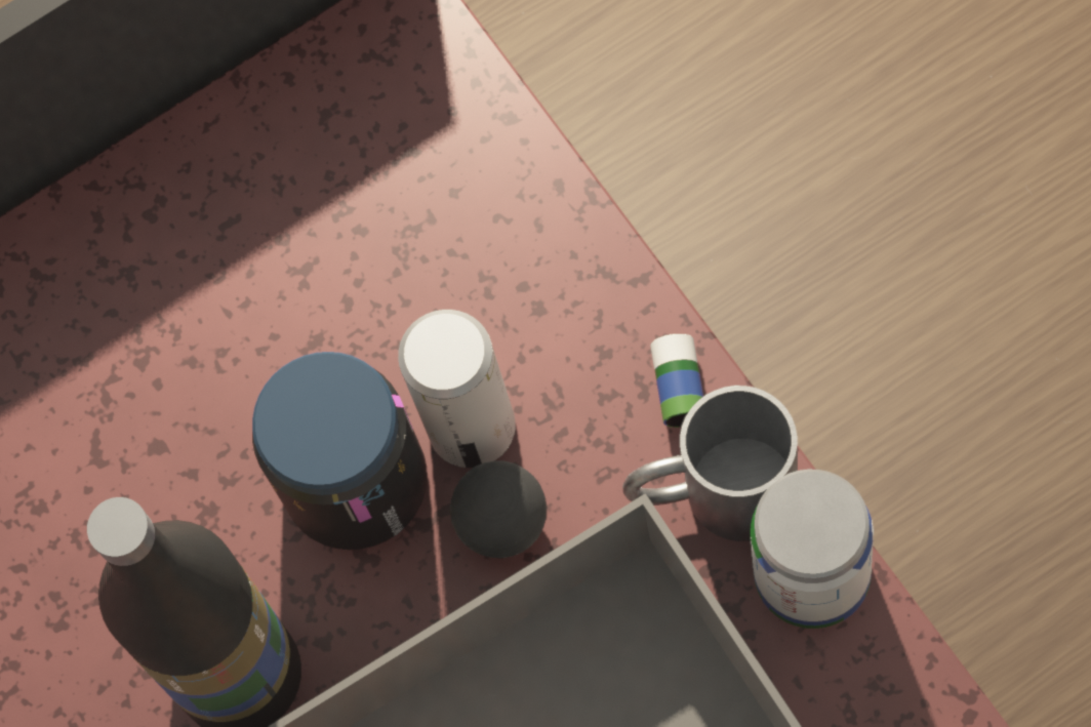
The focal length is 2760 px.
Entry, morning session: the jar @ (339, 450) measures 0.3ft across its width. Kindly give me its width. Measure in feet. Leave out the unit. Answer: 0.3
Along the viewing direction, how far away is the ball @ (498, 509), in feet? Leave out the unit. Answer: 5.5
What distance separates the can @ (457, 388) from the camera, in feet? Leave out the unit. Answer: 5.3
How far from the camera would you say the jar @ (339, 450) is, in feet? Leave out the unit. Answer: 5.4
